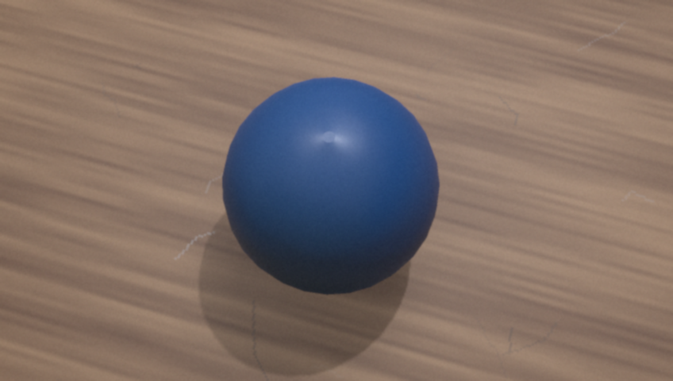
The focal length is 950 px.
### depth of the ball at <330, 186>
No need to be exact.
Estimated at 22 centimeters.

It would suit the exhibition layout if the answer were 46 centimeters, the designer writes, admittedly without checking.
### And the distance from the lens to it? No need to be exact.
It's 22 centimeters away.

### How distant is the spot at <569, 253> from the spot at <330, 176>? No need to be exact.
Straight line: 9 centimeters.

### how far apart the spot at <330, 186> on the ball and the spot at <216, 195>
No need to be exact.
approx 7 centimeters

